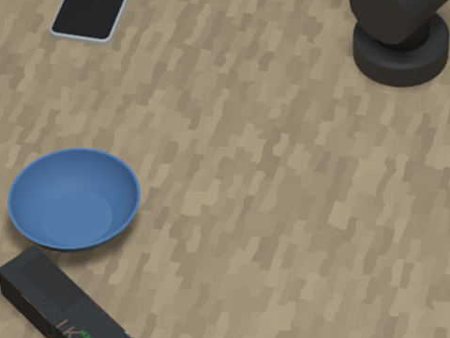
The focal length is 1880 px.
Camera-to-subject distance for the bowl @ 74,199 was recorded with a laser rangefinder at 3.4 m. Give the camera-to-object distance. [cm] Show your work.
Distance from the camera ≈ 340.0 cm (from the question)
So the depth is 340.0 cm.
